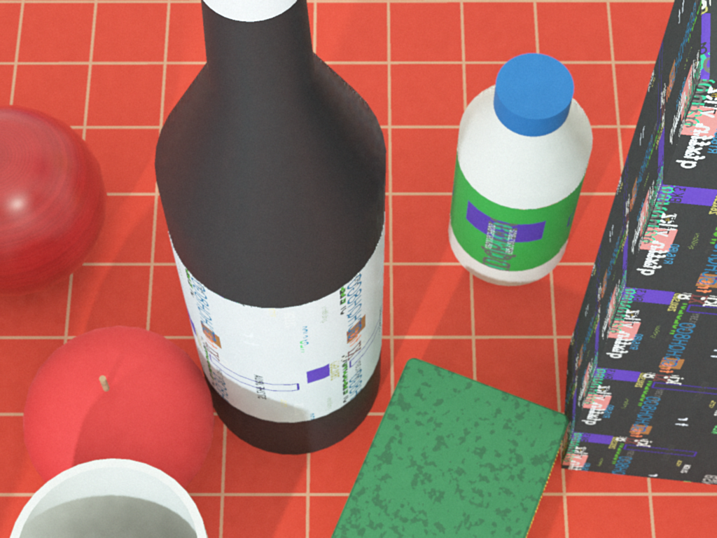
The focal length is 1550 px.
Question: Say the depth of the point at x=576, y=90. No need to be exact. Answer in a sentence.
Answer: That's 29 in.

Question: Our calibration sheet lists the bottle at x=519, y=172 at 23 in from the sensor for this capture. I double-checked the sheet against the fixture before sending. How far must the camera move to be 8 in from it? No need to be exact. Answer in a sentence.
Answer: That would be 15 in.

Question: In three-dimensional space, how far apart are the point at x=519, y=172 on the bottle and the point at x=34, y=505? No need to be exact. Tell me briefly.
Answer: Straight line: 8 in.

